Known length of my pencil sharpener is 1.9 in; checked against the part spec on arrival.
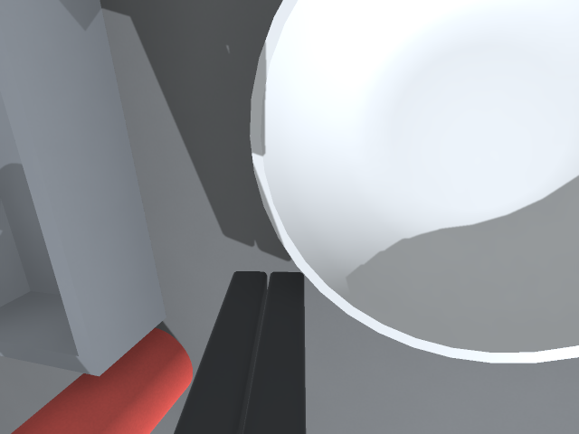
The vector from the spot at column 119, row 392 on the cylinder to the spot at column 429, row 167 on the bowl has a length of 5 in.
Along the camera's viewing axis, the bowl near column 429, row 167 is 4 in out.
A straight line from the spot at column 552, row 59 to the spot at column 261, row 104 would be 3 in long.
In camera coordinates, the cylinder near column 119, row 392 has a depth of 6 in.
